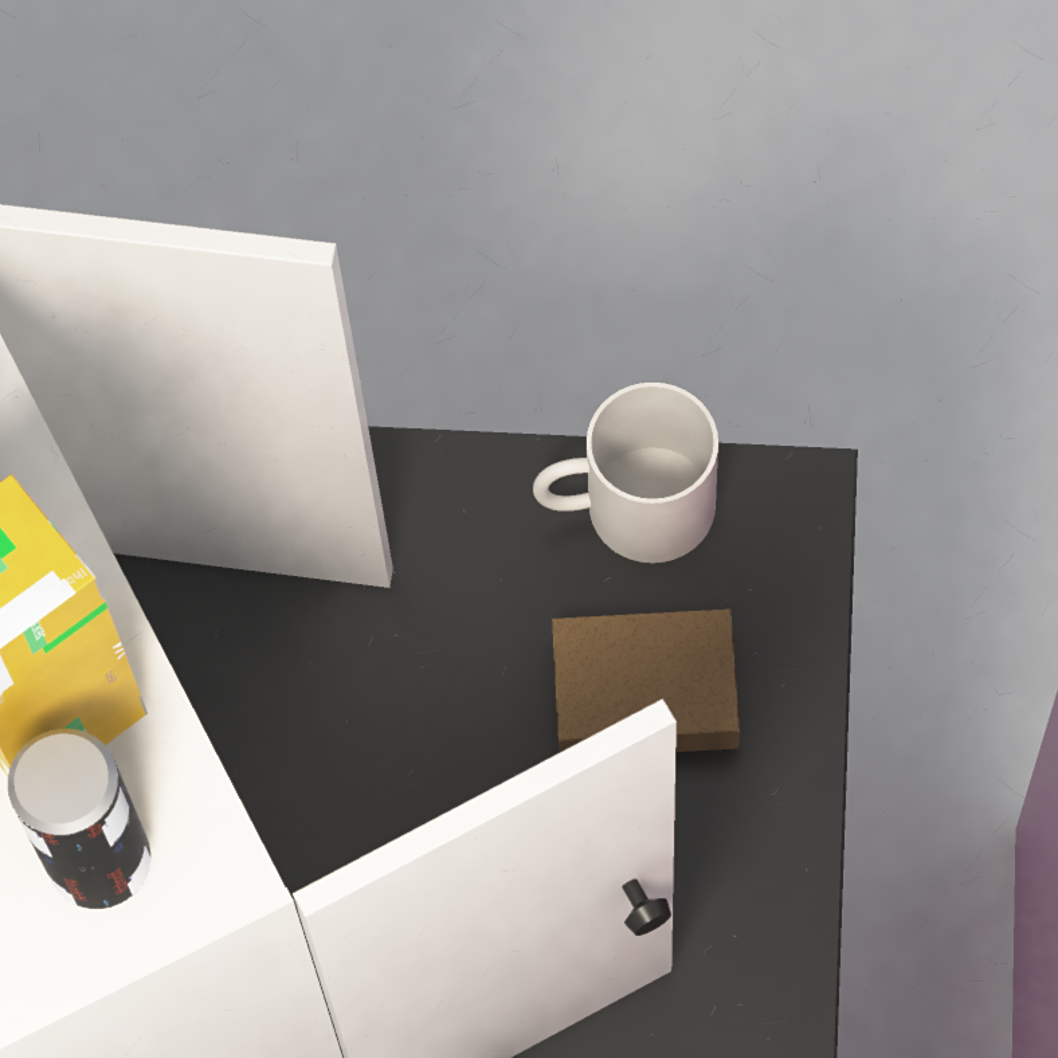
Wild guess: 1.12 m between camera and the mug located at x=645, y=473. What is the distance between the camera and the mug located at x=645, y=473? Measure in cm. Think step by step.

True span ≈ 10.7 cm
Opposite edges: (589, 424), (708, 531)
Span in pixels = √((708 - 589)² + (531 - 424)²) = 160 px
Focal length ≈ 3700 px
Depth = focal length × true span / span in pixels = 3700 × 10.7 / 160 = 247.4 cm
